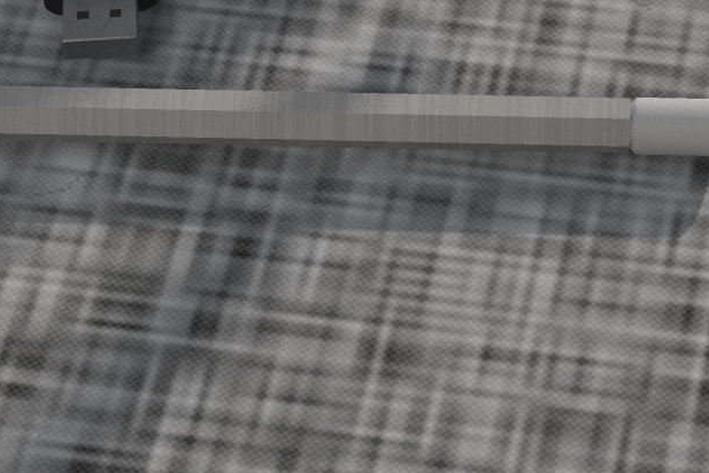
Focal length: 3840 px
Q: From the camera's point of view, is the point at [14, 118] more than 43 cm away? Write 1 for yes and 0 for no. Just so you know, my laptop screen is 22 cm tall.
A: 1
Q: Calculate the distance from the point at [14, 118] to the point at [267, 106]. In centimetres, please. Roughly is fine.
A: 4
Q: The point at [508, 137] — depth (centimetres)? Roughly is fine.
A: 60
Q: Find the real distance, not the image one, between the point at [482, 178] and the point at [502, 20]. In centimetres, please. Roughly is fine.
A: 4
